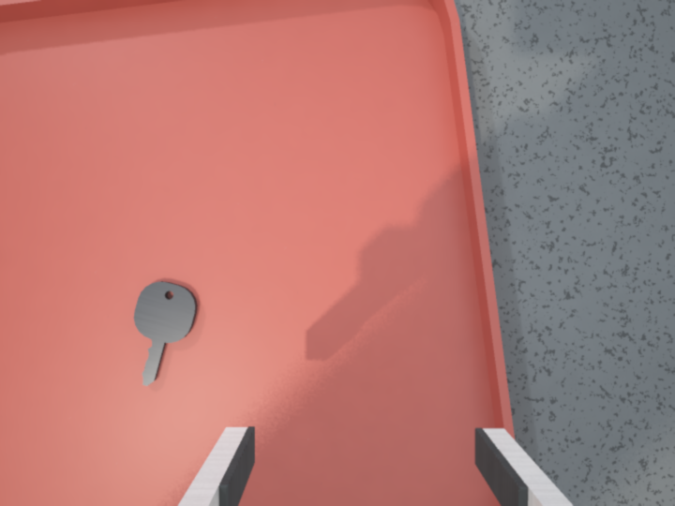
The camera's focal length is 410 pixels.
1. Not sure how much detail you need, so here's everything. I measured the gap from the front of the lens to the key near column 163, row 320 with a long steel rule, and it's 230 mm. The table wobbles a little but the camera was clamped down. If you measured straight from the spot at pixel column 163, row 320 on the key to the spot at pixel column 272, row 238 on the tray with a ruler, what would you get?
I get 77 mm.
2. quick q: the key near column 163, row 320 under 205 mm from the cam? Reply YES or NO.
NO
